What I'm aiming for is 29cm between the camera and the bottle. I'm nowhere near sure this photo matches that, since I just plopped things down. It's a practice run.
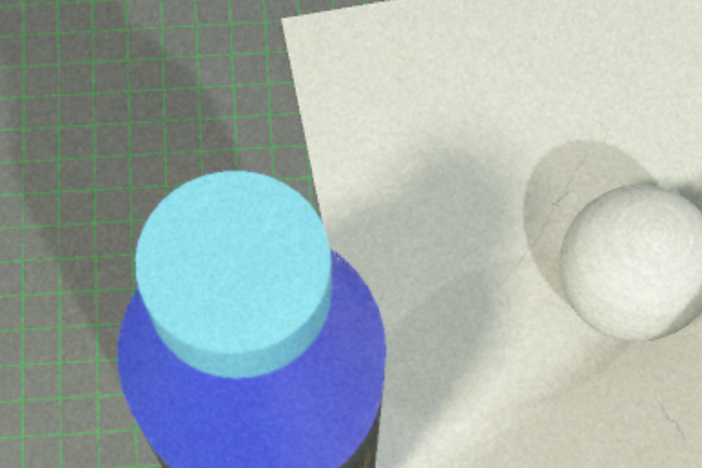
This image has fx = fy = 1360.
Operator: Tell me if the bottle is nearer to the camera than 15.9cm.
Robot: No.
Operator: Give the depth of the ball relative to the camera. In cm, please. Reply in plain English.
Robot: Along the camera's viewing axis, the ball is 32.5cm out.
